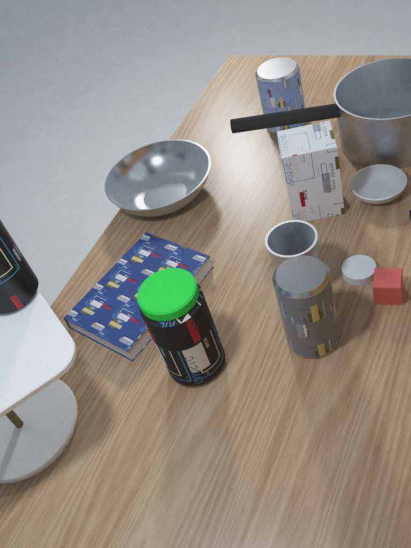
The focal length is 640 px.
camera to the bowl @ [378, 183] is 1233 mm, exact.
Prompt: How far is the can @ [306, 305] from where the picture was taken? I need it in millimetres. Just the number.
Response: 907

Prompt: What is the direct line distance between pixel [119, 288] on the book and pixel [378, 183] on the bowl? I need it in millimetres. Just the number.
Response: 535

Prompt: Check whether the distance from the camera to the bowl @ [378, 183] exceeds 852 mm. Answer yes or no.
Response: yes

